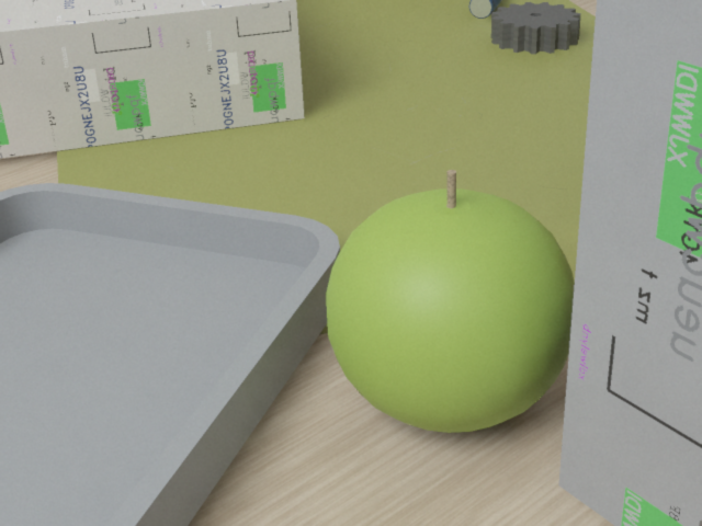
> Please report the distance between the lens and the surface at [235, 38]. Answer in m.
The camera is separated from the surface at [235, 38] by 0.473m.
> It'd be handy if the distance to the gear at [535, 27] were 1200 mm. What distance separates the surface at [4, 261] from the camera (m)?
Measured from the camera, the surface at [4, 261] is 0.386m away.
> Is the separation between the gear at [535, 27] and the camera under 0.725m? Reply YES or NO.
YES
